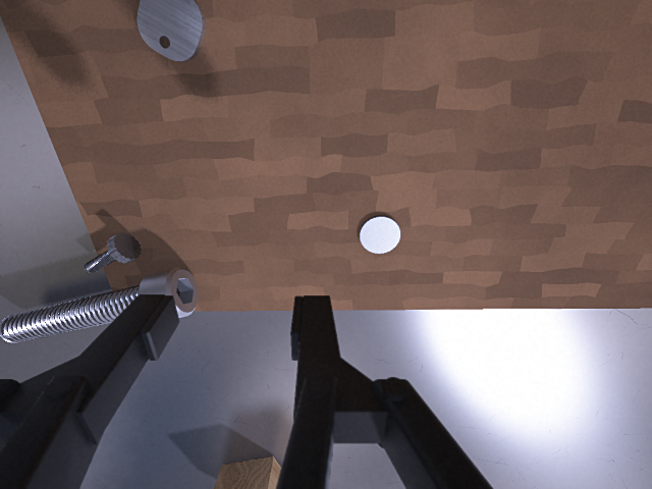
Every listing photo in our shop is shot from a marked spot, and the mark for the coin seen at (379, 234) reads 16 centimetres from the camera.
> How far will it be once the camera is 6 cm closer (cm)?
10
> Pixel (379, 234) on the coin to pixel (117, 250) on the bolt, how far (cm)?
12.9
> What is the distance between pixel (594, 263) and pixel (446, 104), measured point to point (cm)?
11.6
